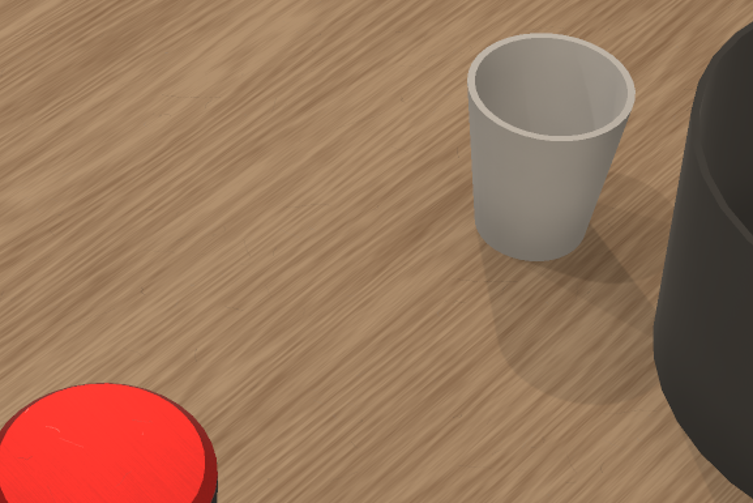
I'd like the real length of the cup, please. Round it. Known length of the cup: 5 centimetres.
5 centimetres
